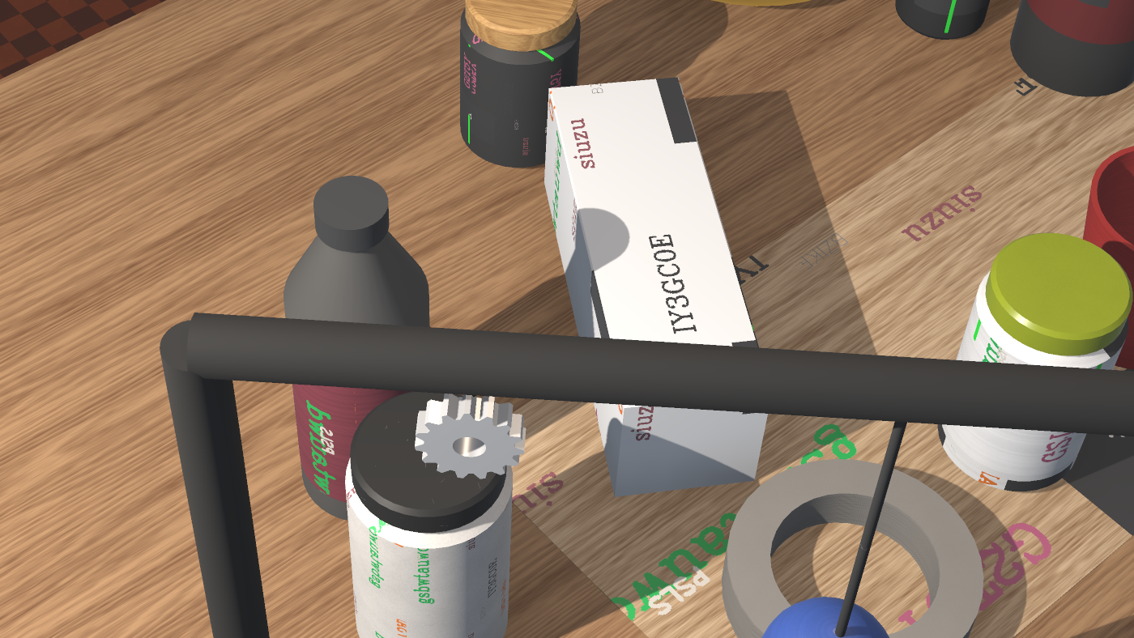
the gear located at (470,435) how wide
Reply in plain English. The gear located at (470,435): about 0.028 meters.
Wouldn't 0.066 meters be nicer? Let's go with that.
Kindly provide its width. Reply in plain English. Maybe 0.028 meters.
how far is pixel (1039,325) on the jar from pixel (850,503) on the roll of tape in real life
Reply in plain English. About 0.126 meters, straight-line.
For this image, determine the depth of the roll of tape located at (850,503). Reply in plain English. Roughly 0.905 meters from the viewpoint.
